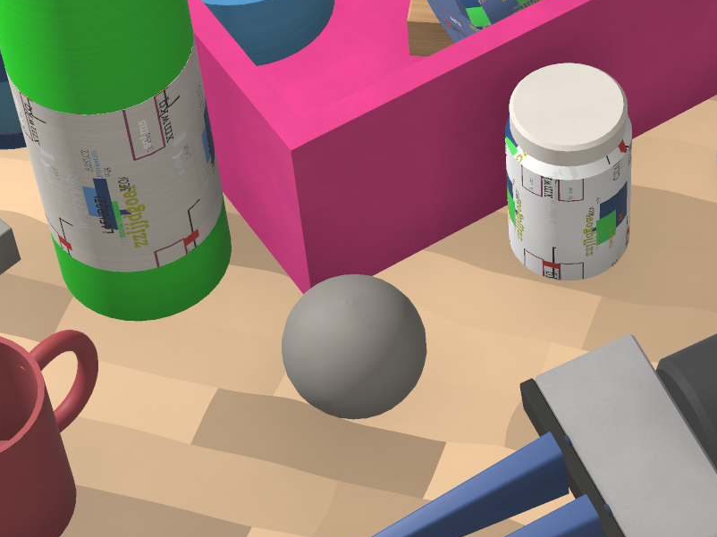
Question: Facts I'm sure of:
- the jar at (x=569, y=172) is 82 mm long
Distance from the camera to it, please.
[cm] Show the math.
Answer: Actual size = 8.2 cm (given)
Edges: (568, 63), (568, 280)
Size in the image = 280 - 63 = 217 px
Focal length ≈ 2470 px
Distance from the camera = focal length * actual size / size in the image = 2470 * 8.2 / 217 = 93.3 cm
